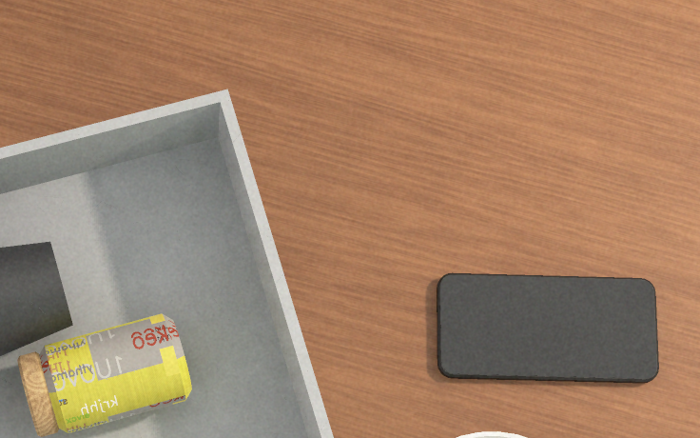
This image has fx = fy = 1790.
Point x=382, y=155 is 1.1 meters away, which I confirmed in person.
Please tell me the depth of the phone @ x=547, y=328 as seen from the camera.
1.07 meters.
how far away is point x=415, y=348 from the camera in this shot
Depth: 1.067 meters.
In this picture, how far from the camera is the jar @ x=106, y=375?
The depth is 0.99 meters.
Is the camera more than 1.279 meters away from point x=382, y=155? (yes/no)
No.
